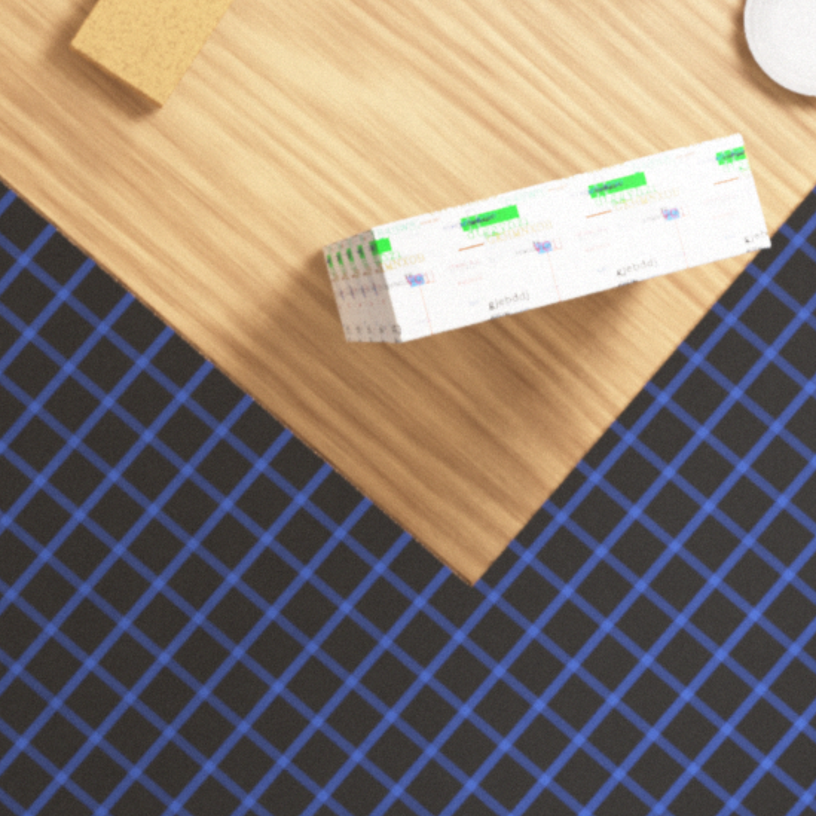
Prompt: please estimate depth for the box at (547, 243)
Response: Roughly 1.44 m from the viewpoint.

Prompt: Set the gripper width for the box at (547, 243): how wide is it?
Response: The box at (547, 243): about 0.06 m.

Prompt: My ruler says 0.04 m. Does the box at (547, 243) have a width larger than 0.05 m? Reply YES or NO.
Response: NO

